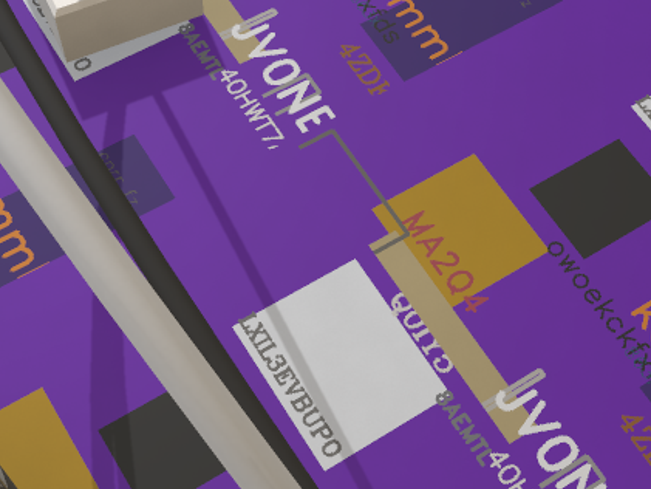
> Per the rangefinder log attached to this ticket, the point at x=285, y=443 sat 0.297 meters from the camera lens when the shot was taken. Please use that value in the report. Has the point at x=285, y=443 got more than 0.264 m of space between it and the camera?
yes
